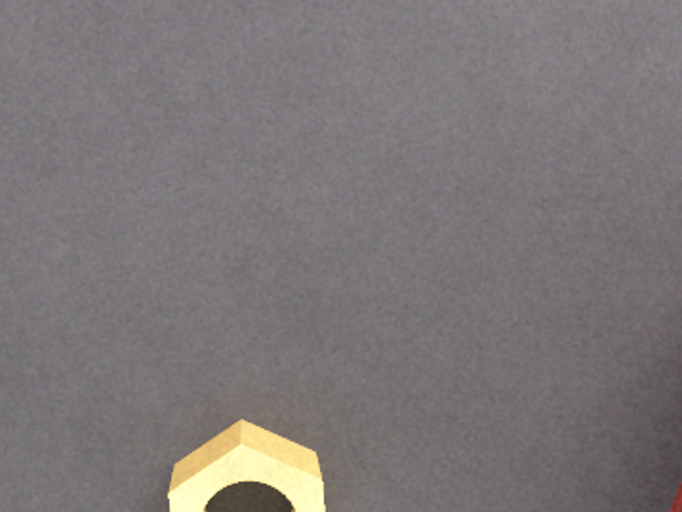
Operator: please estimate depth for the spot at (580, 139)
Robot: 198 millimeters.
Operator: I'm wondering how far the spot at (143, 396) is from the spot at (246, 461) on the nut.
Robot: 30 millimeters.
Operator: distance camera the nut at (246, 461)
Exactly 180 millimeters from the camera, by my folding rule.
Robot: 180 millimeters.
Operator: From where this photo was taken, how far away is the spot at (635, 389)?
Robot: 205 millimeters.
